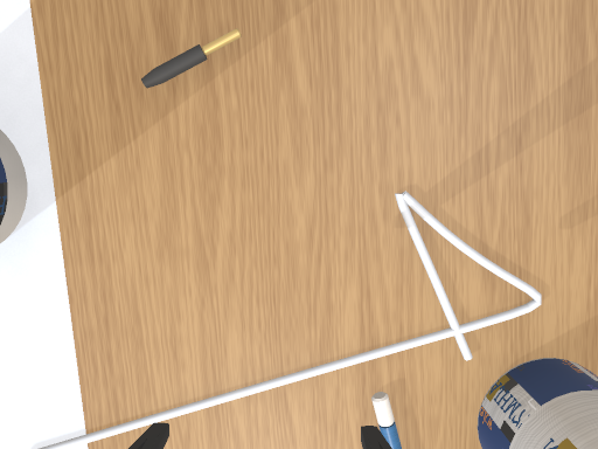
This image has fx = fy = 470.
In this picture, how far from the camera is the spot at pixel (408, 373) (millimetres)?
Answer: 228 millimeters
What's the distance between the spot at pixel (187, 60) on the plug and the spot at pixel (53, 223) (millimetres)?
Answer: 98 millimeters
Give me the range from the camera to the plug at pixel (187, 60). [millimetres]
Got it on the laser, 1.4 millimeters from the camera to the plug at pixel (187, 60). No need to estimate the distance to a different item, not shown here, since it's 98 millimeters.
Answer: About 200 millimeters, going by the photo. Is 1.4 millimeters a typo?
